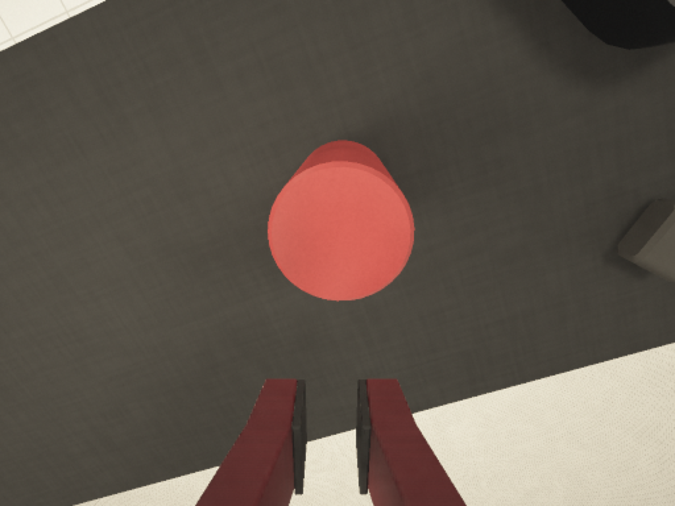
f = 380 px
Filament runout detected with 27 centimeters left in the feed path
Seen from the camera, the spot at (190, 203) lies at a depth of 19 centimeters.
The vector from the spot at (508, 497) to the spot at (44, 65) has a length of 198 centimeters.
